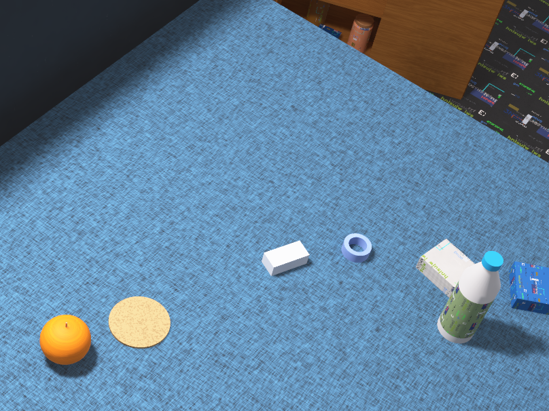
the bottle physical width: 0.06 m
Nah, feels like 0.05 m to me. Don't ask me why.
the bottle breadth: 0.06 m
